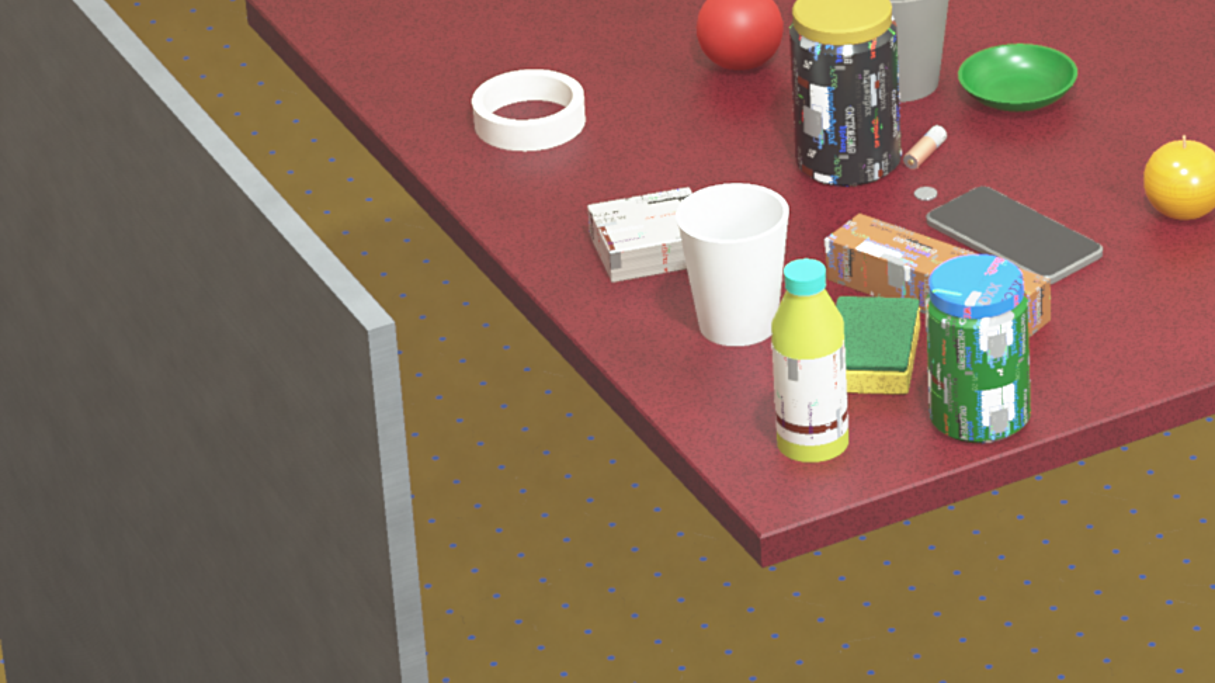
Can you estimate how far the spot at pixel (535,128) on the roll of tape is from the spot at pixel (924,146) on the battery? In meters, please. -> Roughly 0.32 meters
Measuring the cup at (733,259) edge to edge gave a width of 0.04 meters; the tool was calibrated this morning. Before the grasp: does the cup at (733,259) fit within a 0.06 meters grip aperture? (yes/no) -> Yes
